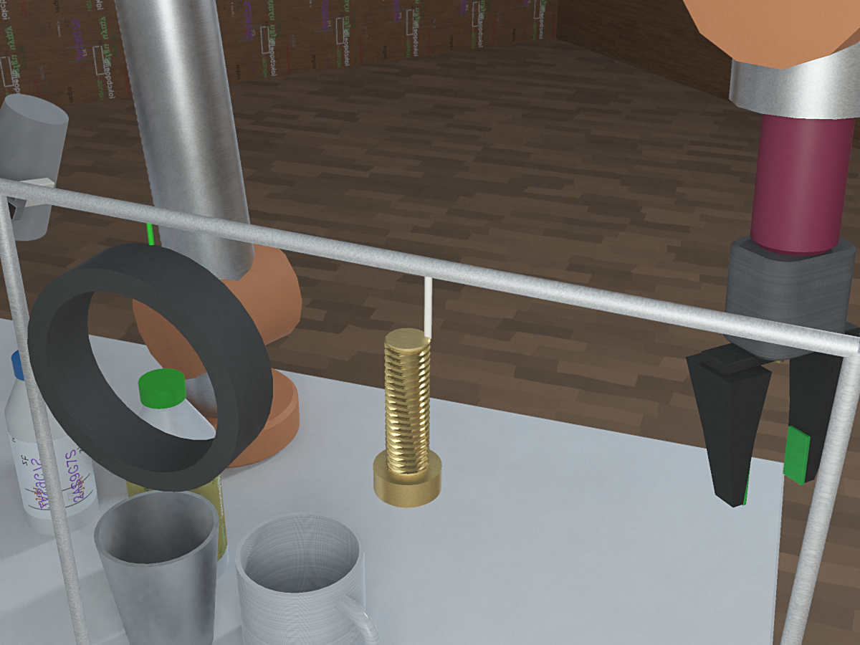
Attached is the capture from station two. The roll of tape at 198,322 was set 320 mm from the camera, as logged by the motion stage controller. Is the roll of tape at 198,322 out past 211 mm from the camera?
yes

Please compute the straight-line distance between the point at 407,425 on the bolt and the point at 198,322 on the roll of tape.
I get 69 mm.

